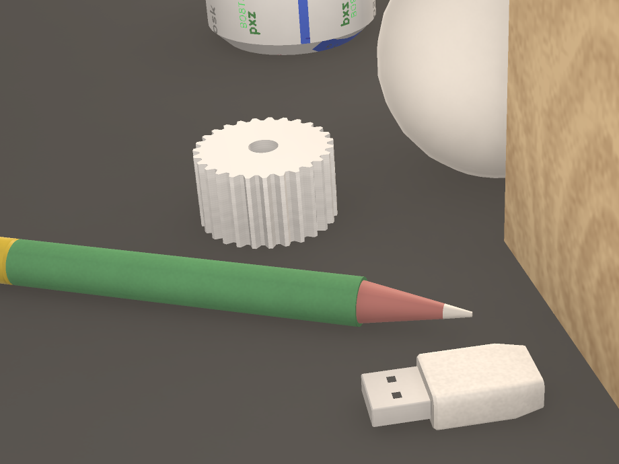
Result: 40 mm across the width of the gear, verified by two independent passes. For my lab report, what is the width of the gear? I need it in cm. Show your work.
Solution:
True span: about 4.0 cm (as stated)
So the width is 4.0 cm.
